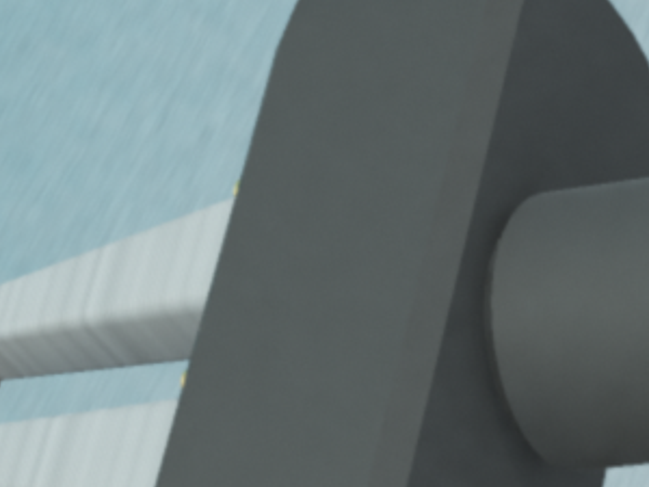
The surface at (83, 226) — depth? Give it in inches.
Depth: 95.1 inches.

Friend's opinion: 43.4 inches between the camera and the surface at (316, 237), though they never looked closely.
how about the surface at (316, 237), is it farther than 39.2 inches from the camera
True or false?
false

